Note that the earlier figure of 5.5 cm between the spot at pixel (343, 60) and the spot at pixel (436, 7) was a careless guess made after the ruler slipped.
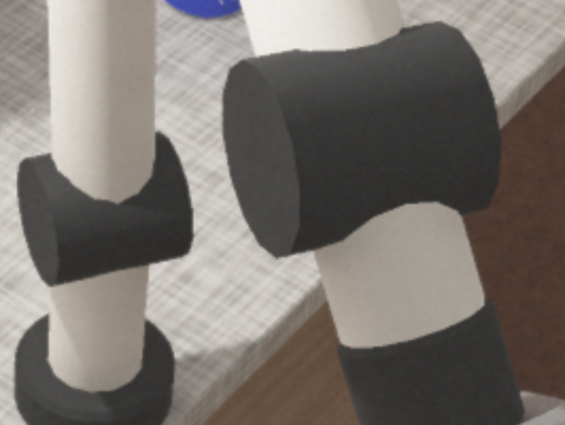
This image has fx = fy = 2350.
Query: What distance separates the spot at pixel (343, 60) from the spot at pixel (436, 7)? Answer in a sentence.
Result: Going straight from the spot at pixel (343, 60) to the spot at pixel (436, 7) covers 88.9 cm.
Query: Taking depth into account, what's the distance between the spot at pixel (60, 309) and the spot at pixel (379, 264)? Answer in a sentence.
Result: In the real scene, the spot at pixel (60, 309) and the spot at pixel (379, 264) are separated by 52.2 cm, point to point.
